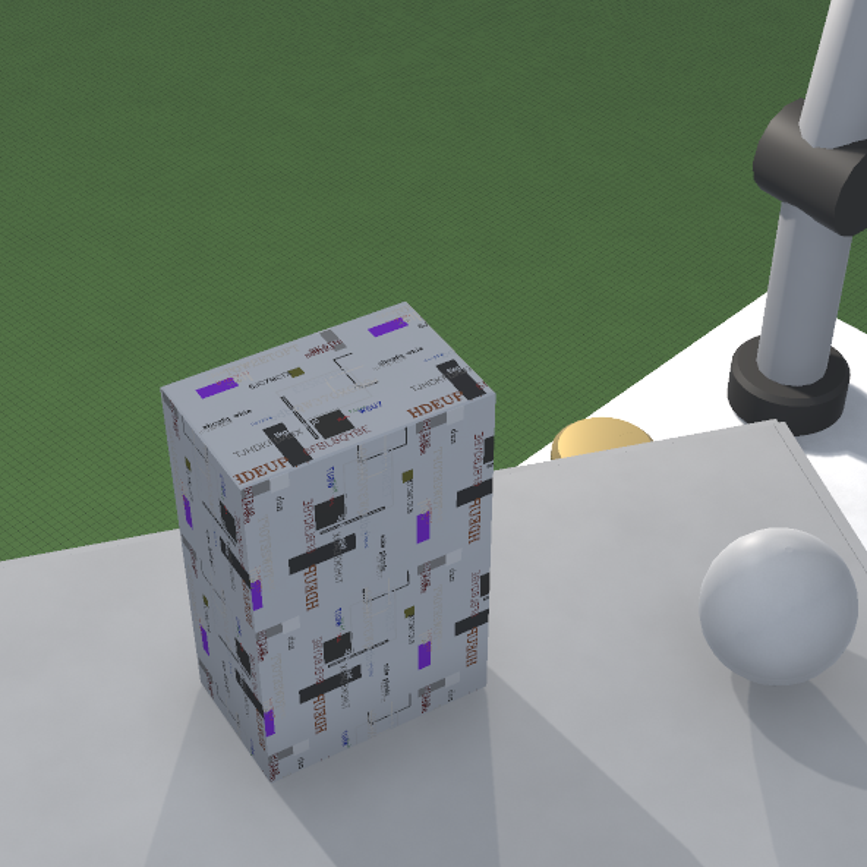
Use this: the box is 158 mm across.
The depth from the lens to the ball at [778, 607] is 972 mm.
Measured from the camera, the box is 877 mm away.
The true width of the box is 158 mm.
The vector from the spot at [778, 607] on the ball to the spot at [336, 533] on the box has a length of 249 mm.
